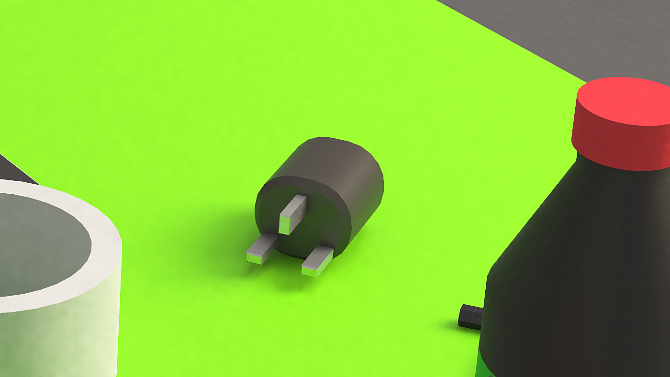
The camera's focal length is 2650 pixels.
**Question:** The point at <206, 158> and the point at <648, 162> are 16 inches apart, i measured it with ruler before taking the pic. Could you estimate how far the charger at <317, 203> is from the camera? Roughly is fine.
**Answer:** ~38 inches

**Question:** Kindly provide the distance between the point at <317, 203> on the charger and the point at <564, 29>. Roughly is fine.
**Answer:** ~92 inches

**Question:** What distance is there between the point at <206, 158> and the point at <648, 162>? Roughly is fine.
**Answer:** 16 inches

